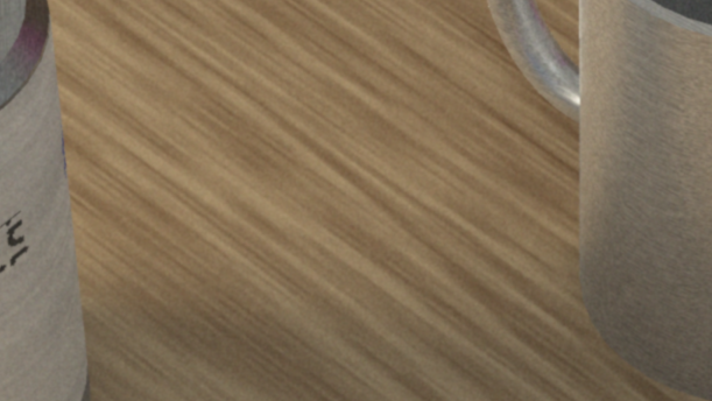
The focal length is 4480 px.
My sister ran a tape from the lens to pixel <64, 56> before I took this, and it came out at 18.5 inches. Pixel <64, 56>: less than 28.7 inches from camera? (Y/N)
Y.
